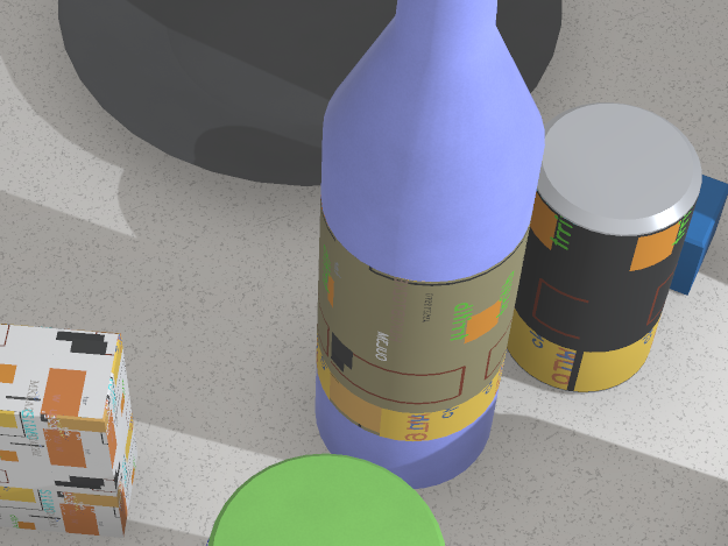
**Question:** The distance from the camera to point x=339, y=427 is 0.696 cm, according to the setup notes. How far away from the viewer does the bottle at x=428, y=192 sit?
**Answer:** 0.557 m

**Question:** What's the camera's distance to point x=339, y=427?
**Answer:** I think there's been a mix-up: it looks like 0.696 m, not 0.696 cm.

